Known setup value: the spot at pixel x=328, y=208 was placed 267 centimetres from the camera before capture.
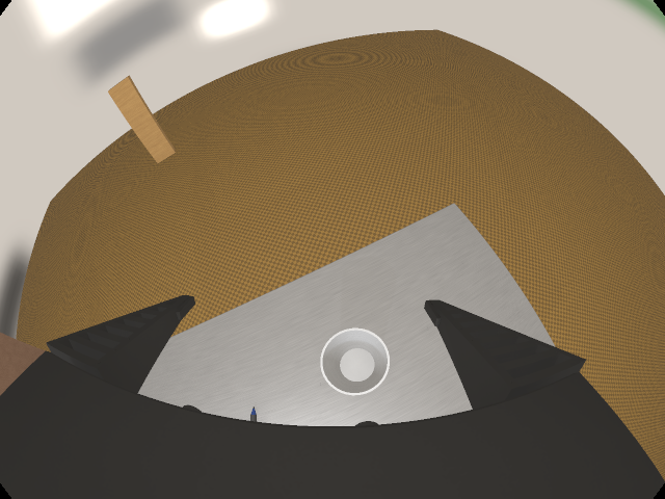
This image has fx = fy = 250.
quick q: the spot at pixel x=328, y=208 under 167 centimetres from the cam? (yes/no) No
